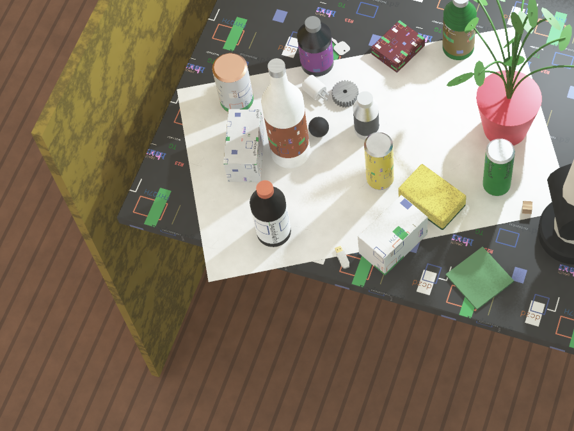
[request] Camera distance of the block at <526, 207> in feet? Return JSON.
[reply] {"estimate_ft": 8.4}
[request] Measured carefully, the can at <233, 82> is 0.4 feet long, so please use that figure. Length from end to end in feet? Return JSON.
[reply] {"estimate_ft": 0.4}
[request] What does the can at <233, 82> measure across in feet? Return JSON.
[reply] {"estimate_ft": 0.2}
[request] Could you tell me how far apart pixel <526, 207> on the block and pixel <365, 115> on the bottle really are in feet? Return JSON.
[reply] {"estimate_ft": 1.2}
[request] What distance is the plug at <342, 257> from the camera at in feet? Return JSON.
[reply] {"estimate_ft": 8.7}
